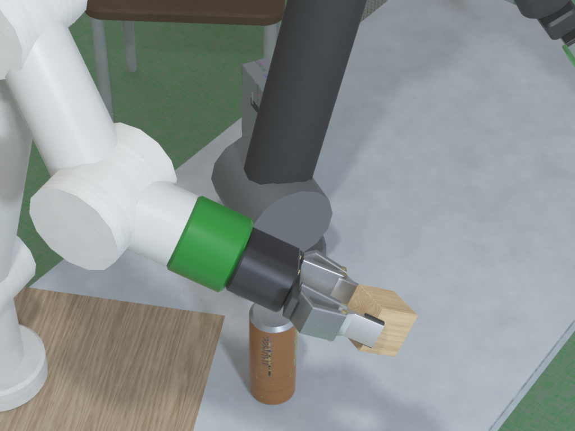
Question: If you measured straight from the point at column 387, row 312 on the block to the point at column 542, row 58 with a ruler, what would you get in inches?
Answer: approx 38.4in

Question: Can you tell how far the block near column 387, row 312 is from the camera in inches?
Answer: 39.4in from the camera.

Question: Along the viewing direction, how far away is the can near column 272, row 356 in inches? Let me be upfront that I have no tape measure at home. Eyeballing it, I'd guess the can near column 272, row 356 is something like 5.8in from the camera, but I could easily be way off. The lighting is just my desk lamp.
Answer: 51.8in or so.

